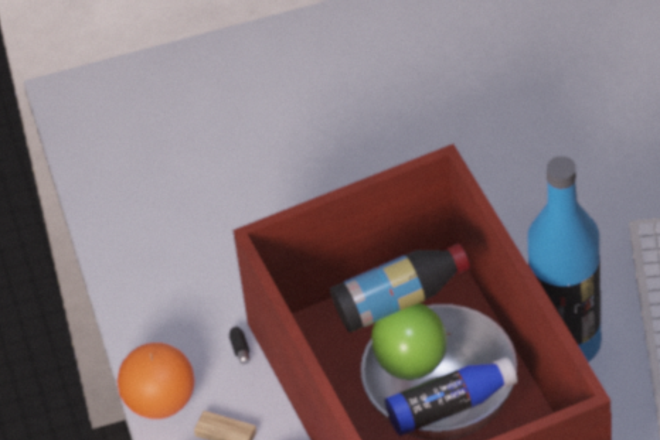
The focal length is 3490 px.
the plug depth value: 382 cm
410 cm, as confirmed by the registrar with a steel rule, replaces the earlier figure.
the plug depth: 410 cm
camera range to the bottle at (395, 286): 394 cm
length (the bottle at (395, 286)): 16 cm
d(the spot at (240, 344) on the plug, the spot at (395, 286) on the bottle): 25 cm
